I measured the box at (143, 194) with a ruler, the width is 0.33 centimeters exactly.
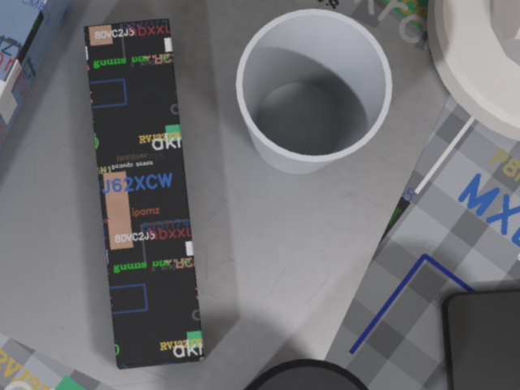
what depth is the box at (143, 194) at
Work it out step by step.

0.33 centimeters can't be right, so I'll go by the picture.
Physical span ≈ 4.6 cm
Opposite edges: (100, 198), (186, 189)
Apparent span = √((186 − 100)² + (198 − 189)²) = 86 px
Focal length ≈ 1570 px
Depth = focal length × physical span ÷ apparent span = 1570 × 4.6 ÷ 86 = 84.0 cm
